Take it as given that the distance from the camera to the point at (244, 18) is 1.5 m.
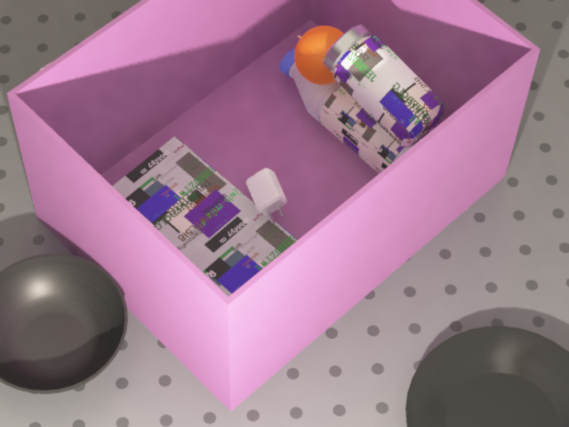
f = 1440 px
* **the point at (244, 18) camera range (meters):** 1.5
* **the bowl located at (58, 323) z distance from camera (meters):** 1.4
